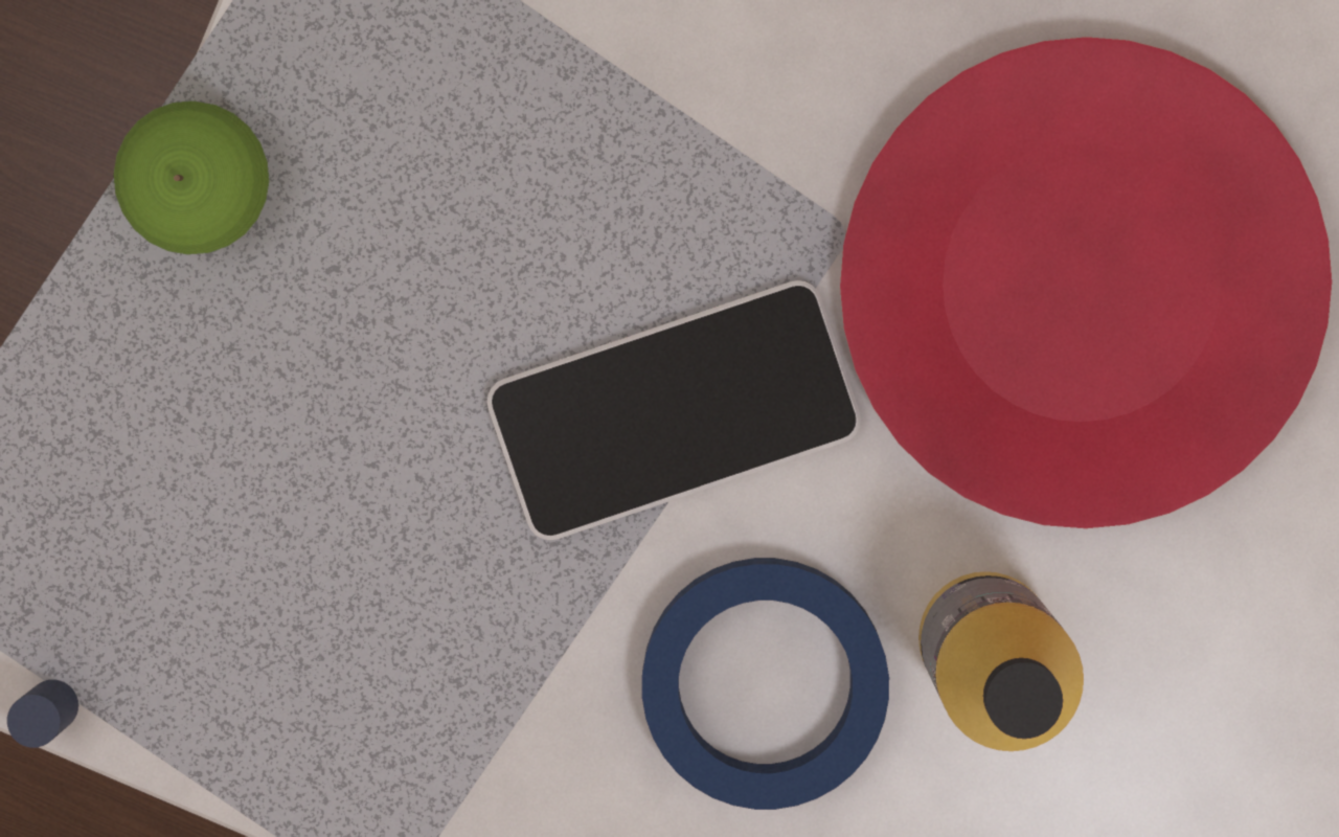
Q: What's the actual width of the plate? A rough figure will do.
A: About 0.2 m
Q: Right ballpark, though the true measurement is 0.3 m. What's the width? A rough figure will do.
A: 0.3 m
